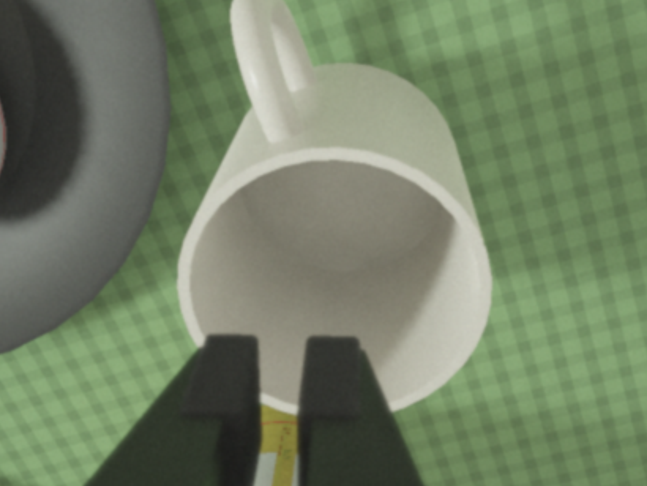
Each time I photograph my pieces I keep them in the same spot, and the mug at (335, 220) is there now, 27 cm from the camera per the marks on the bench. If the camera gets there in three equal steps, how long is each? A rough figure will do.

9 cm

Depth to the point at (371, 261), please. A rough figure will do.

28 cm

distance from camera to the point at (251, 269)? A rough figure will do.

25 cm

